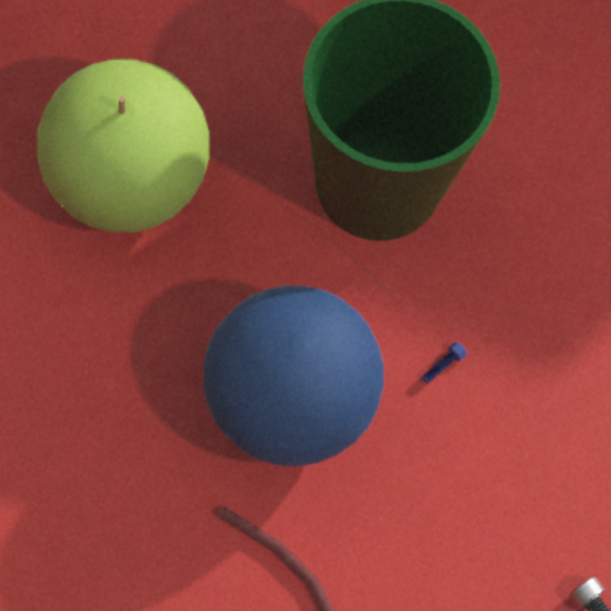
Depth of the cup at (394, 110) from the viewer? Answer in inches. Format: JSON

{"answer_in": 36.4}

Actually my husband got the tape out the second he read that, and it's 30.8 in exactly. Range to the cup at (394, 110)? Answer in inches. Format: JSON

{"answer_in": 30.8}

